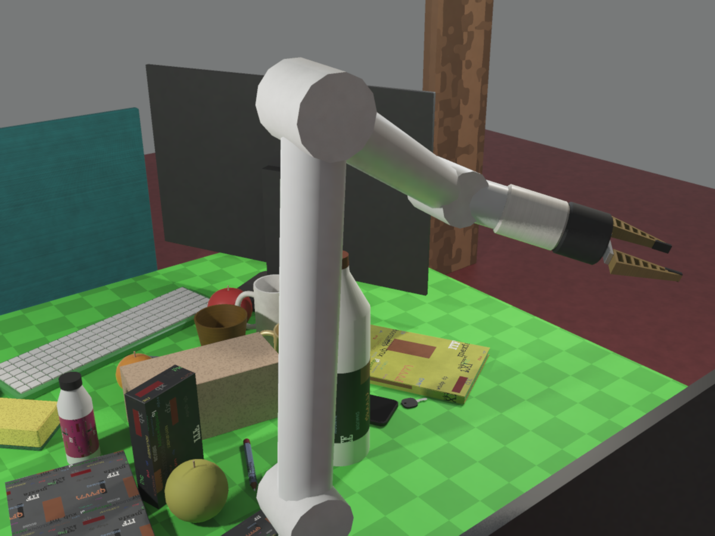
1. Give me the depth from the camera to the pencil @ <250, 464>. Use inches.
44in.
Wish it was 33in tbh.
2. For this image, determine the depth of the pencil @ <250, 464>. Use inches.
44in.
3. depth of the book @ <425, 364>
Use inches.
53.4in.
